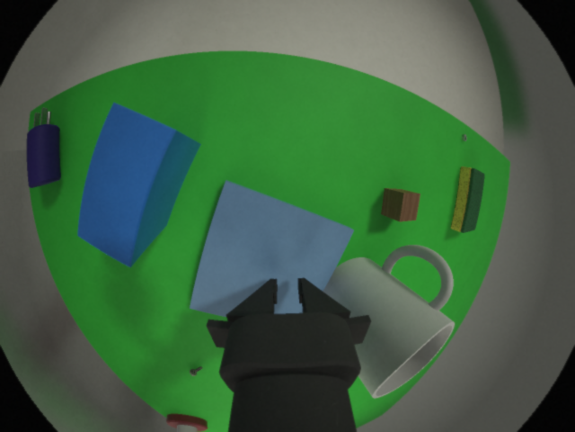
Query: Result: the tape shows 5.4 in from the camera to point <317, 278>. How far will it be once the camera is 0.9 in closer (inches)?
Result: 4.5 in.
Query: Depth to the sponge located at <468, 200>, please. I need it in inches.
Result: 6.4 in.
